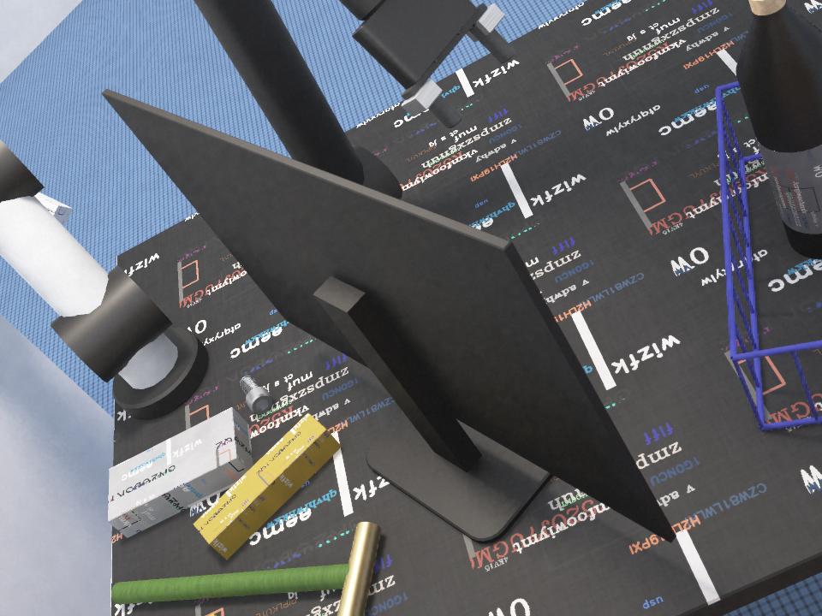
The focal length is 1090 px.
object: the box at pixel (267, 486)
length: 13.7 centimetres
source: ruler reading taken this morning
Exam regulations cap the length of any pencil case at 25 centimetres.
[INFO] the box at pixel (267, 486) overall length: 13.7 centimetres
